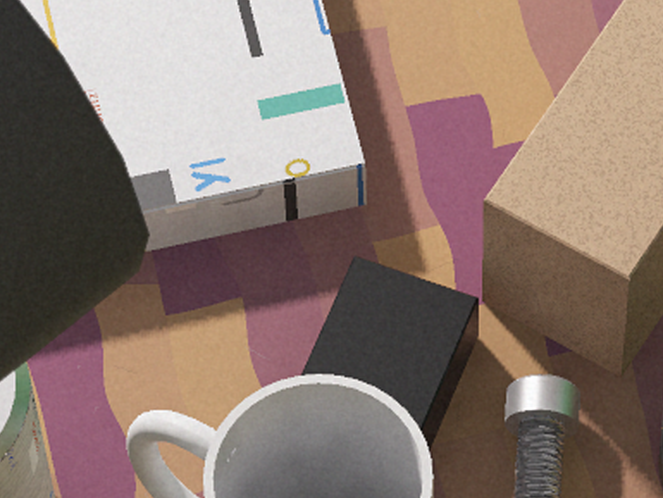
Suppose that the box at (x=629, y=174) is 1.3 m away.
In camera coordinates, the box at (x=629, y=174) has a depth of 1.3 m.
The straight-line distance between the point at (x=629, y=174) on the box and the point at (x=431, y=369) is 0.09 m.
